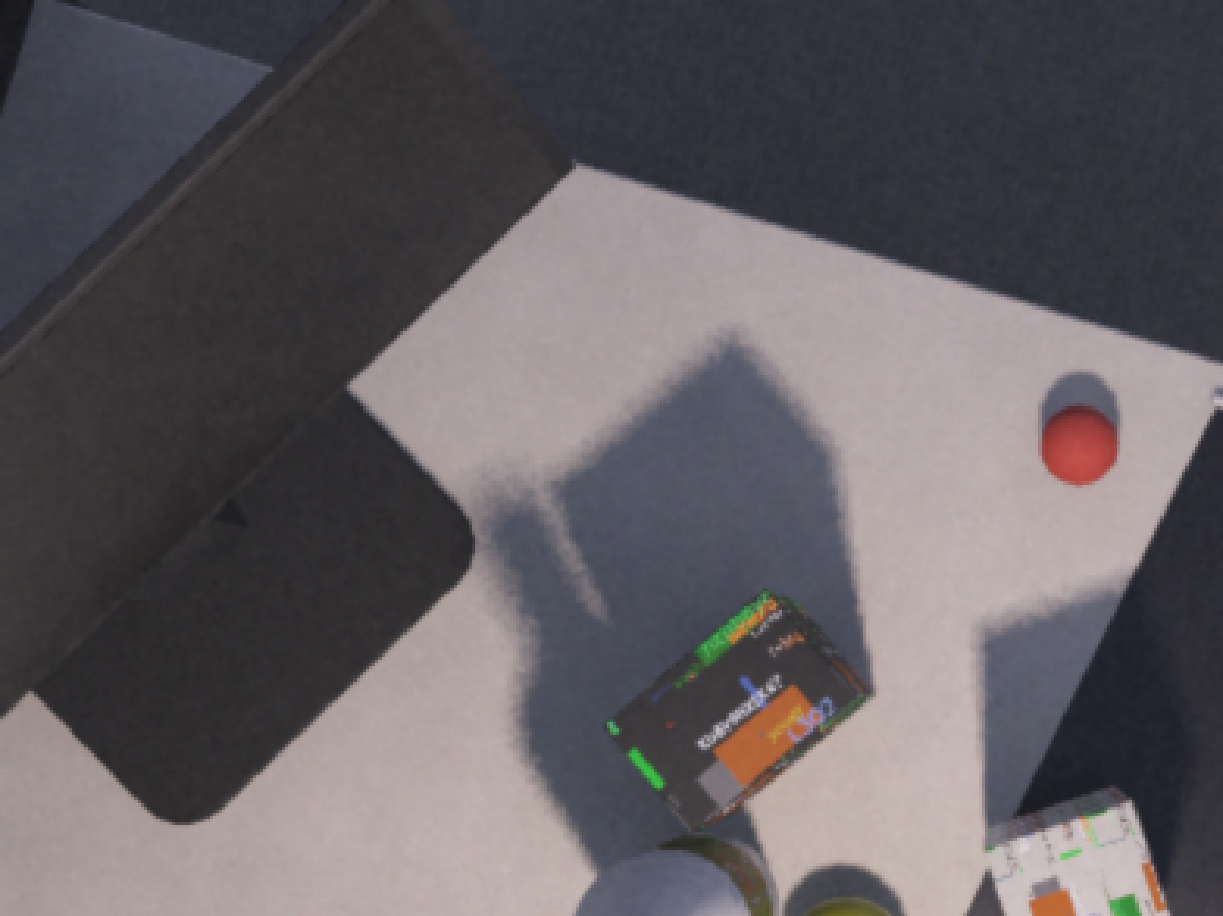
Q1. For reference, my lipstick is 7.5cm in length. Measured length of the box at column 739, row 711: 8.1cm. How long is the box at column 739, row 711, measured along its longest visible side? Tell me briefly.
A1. The span of the box at column 739, row 711 along its longest direction is 8.1cm.

